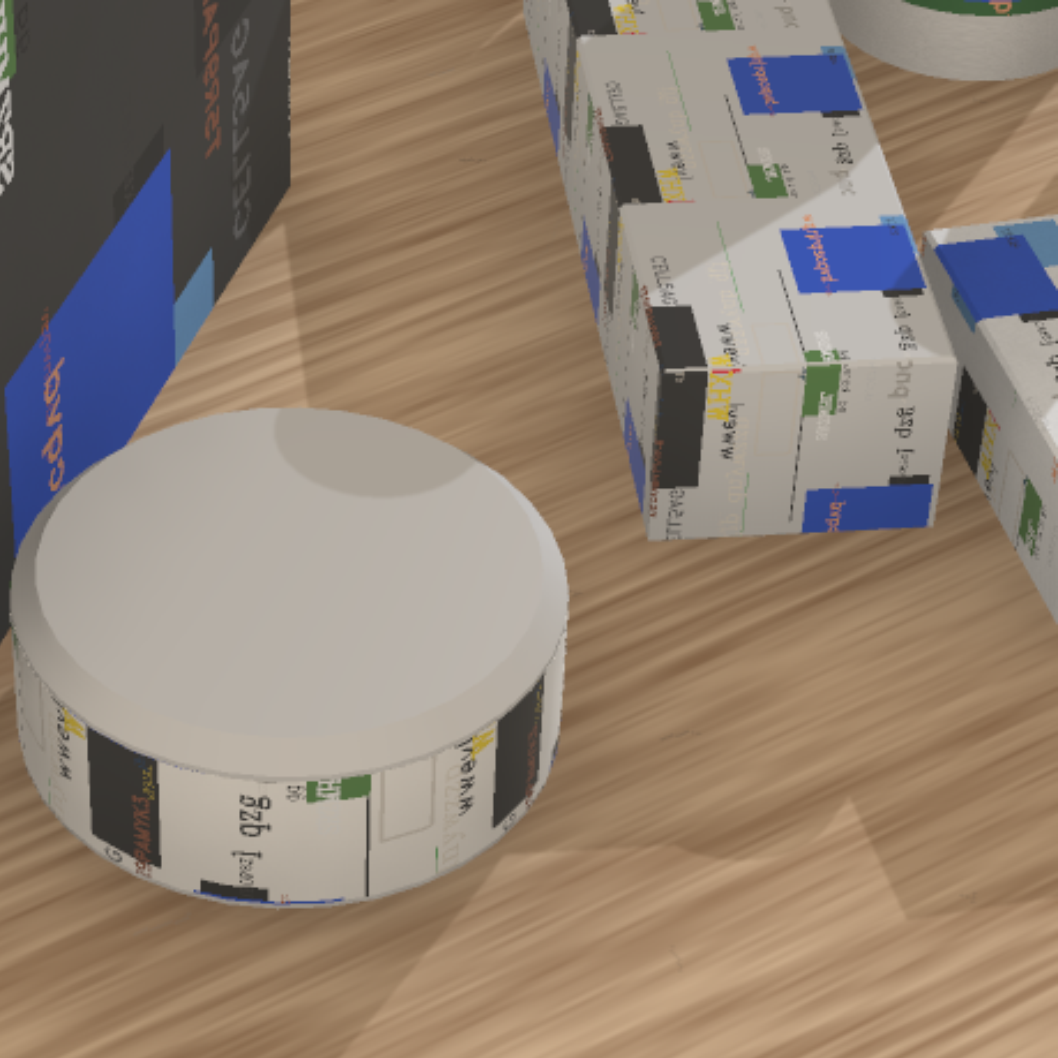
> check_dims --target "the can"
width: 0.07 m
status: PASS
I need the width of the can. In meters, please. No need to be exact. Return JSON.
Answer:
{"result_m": 0.07}
